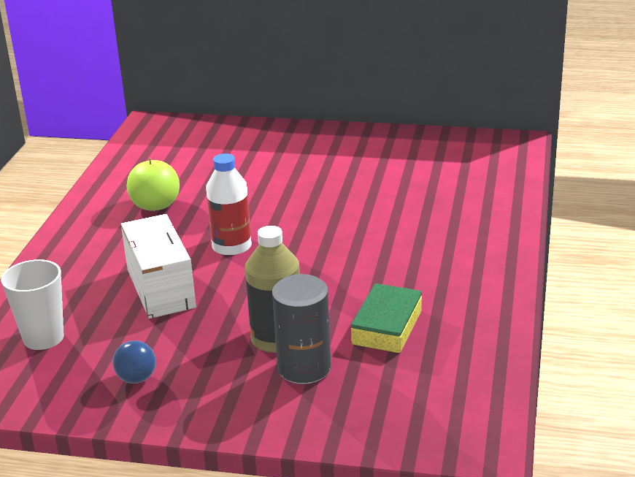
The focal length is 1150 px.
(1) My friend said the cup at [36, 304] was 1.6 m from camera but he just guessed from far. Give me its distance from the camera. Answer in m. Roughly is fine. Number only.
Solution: 1.4
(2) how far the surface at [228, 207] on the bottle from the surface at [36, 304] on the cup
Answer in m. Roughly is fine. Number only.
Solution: 0.3
